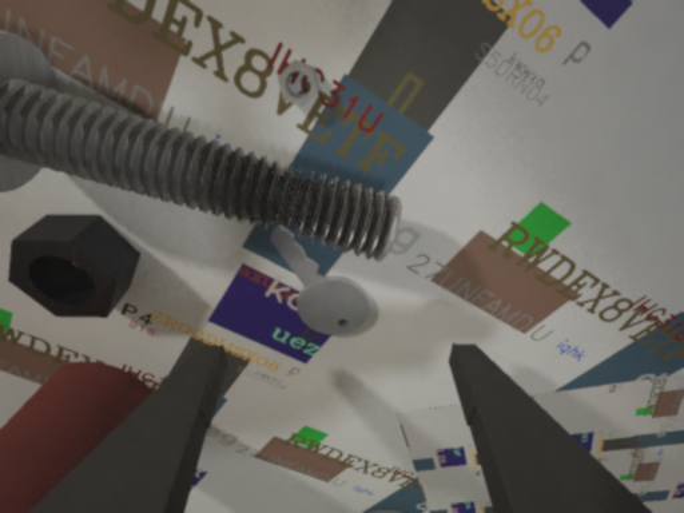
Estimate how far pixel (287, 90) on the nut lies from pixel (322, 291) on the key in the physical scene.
0.07 m
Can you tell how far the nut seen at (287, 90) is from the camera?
0.1 m
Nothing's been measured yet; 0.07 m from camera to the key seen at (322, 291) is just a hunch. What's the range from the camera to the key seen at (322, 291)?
0.15 m
